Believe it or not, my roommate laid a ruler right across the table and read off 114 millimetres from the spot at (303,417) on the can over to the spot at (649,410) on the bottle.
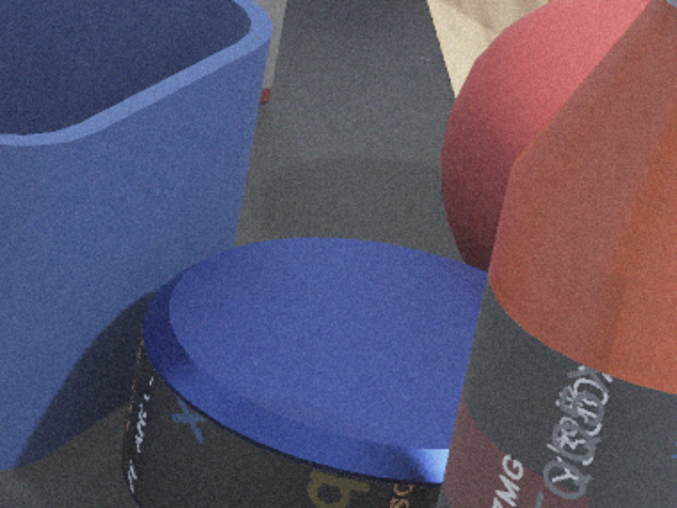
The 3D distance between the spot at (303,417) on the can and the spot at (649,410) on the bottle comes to 114 millimetres.
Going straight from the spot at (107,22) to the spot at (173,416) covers 127 millimetres.
